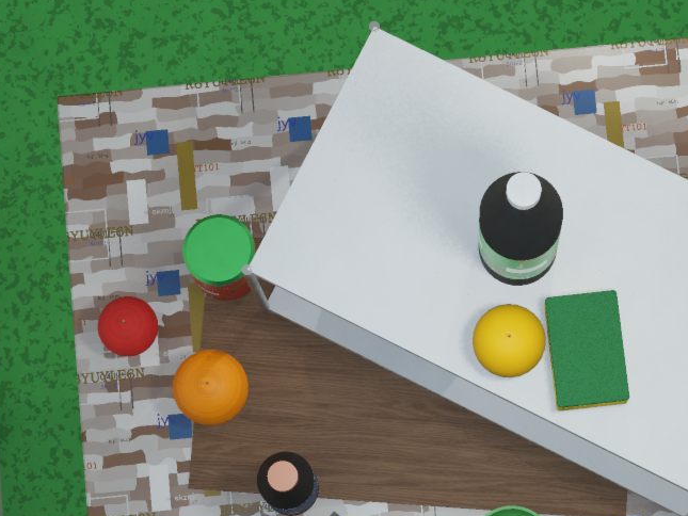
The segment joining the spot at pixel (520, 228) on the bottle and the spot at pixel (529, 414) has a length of 49 centimeters.
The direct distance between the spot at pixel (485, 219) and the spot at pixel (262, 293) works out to 41 centimeters.
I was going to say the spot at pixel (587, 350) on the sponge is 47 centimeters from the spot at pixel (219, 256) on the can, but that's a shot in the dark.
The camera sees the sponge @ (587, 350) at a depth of 273 centimeters.
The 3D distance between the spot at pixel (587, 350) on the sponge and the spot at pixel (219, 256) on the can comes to 43 centimeters.
